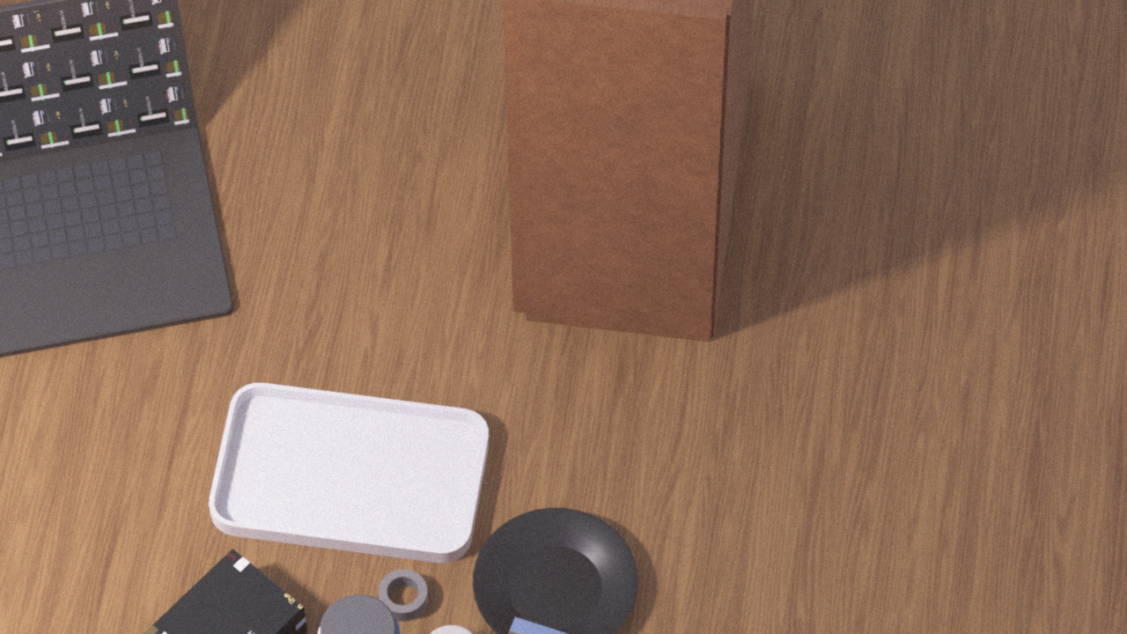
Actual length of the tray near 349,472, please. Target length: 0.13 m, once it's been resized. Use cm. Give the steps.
Distance from the camera ~ 406.5 cm
Edges: (219, 455), (479, 489)
Apparent size = sqrt((479 - 219)**2 + (489 - 455)**2) = 262 px
Focal length ~ 3980 px
Real size = distance from the camera * apparent size / focal length = 406.5 * 262 / 3980 = 26.8 cm
